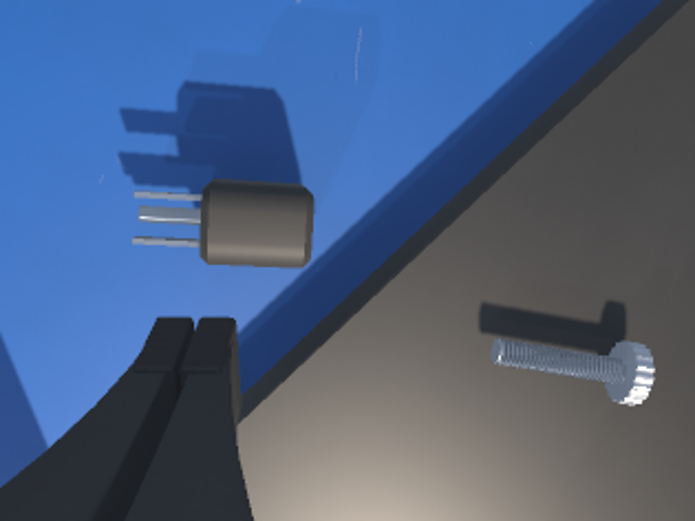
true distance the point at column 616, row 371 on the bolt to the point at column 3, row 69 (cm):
20.1
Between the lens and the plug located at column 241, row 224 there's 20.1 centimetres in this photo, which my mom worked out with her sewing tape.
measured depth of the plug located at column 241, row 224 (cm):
20.1
